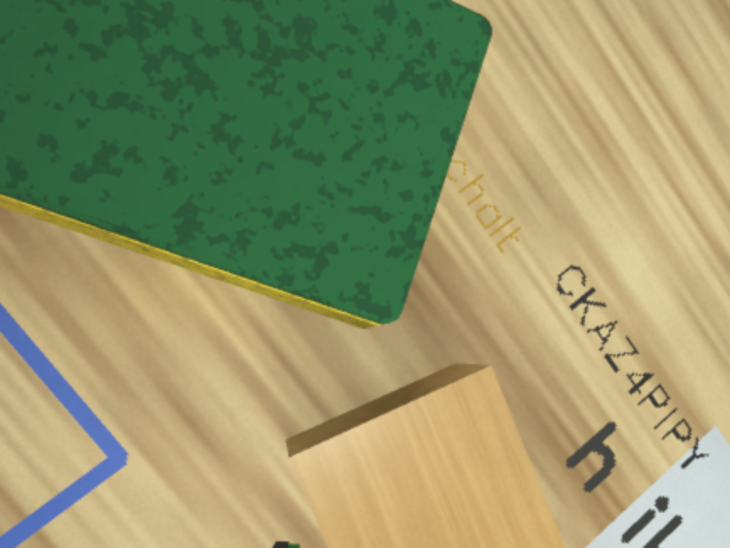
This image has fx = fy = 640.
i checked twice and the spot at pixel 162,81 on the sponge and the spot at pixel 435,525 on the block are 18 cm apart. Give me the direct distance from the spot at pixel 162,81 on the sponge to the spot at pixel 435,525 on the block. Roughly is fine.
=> 18 cm
